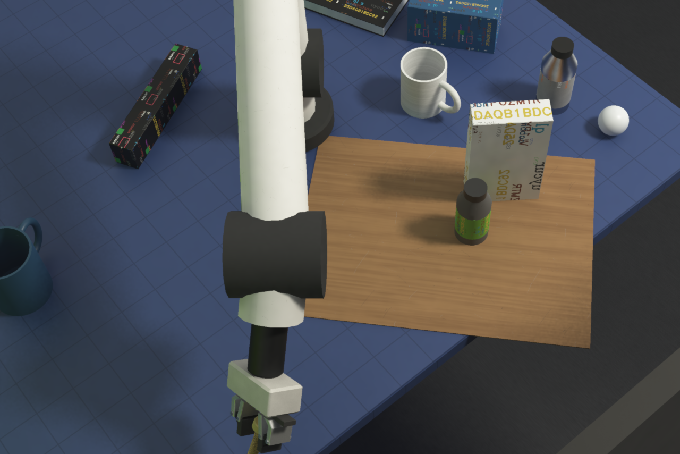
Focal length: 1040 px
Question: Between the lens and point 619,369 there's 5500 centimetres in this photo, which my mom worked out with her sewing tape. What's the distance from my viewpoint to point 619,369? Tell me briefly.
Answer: 5500 centimetres can't be right. It looks like about 230 centimetres.

